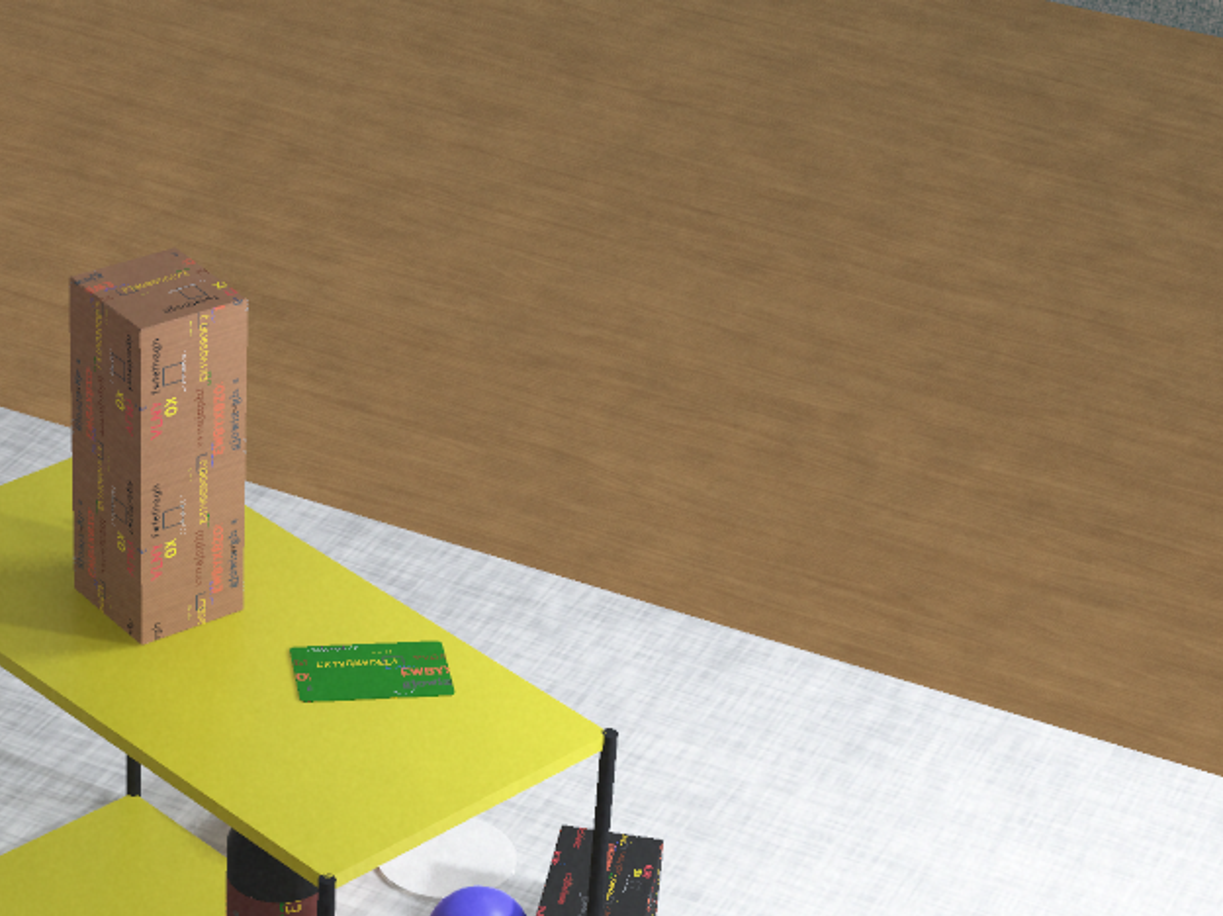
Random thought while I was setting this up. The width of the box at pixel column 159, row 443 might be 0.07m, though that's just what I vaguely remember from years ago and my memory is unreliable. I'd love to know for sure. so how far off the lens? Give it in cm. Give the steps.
True size ~ 9.5 cm
Edges: (73, 447), (245, 444)
Size in the image = sqrt((245 - 73)**2 + (447 - 444)**2) = 172 px
Focal length ~ 3680 px
Distance from the camera = focal length * true size / size in the image = 3680 * 9.5 / 172 = 203.3 cm
